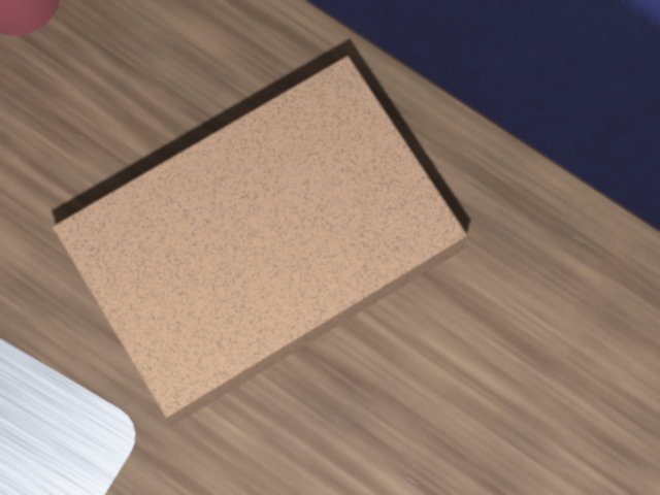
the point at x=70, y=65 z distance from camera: 85 cm
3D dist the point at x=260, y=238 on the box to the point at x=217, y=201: 3 cm
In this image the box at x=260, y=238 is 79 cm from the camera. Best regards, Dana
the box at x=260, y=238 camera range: 79 cm
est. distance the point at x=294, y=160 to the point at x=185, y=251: 7 cm
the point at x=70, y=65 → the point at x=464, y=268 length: 23 cm
